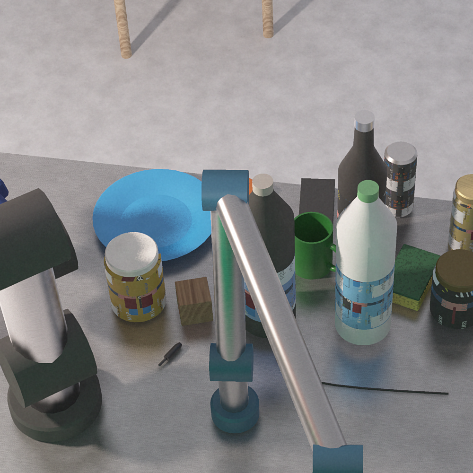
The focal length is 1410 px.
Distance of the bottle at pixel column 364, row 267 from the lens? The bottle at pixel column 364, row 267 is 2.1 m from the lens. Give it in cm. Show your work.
Distance ≈ 210.0 cm (from the question)
No estimate is needed, so the answer is 210.0 cm.
